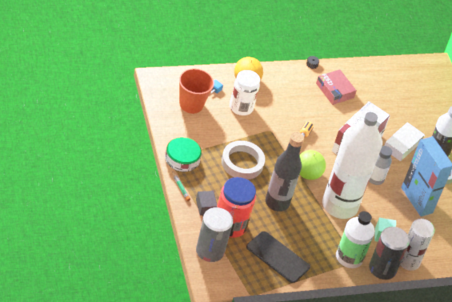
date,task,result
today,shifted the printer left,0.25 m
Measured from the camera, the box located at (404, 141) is 3.62 m away.
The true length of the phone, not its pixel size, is 0.14 m.
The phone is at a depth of 3.34 m.
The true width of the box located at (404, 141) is 0.06 m.
